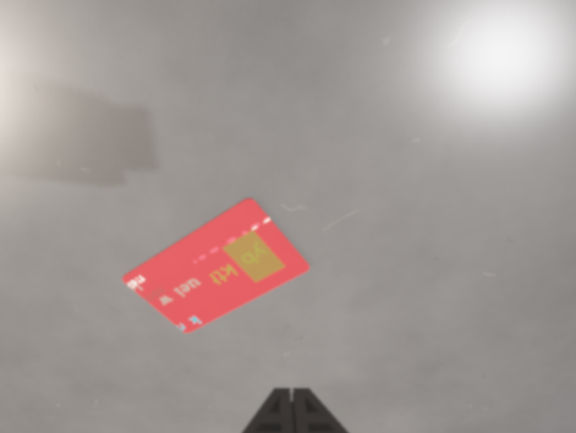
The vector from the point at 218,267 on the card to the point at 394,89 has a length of 12 centimeters.
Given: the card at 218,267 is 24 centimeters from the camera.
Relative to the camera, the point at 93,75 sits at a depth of 18 centimeters.
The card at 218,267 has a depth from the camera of 24 centimeters.
